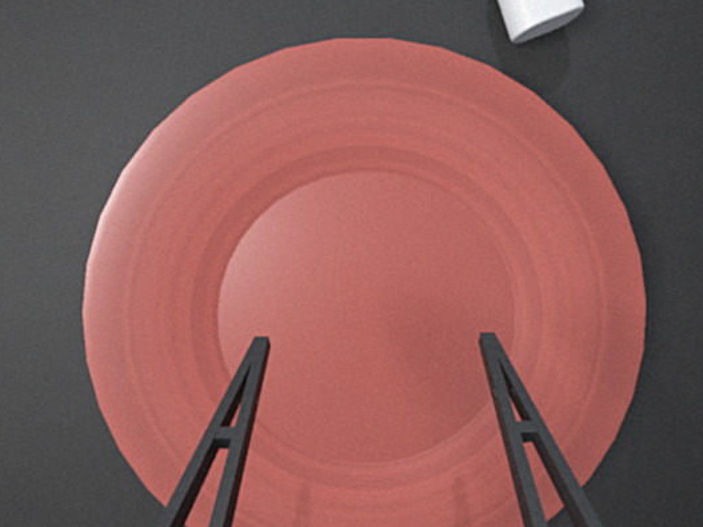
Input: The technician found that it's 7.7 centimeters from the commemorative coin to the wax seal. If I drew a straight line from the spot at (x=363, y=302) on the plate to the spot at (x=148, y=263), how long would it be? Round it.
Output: 9 centimeters
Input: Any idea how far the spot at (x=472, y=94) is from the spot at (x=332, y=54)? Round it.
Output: 5 centimeters
